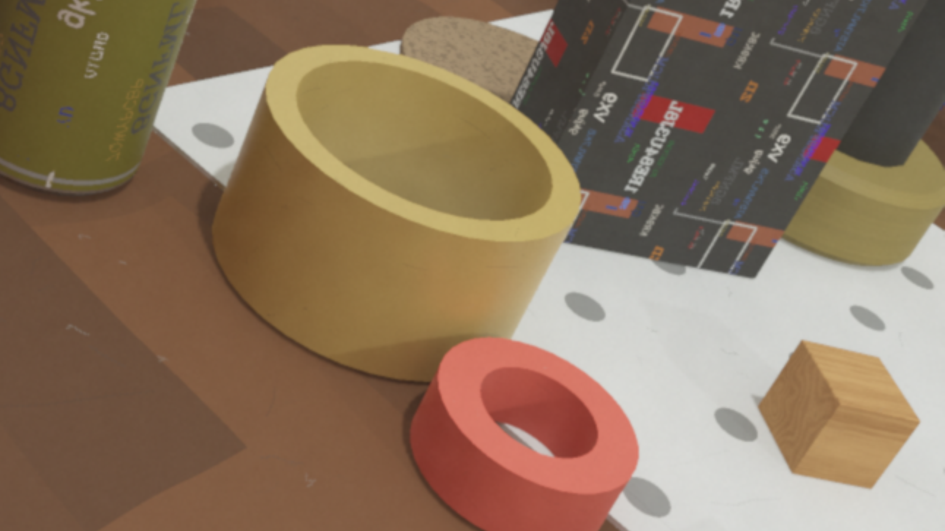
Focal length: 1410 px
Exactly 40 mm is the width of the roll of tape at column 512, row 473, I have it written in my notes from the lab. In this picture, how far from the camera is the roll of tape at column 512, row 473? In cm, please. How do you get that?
True size = 4.0 cm (your figure)
Endpoints: (425, 395), (621, 493)
Apparent size = √((621 - 425)² + (493 - 395)²) = 219 px
Distance from the camera = focal length · true size / apparent size = 1410 · 4.0 / 219 = 25.8 cm
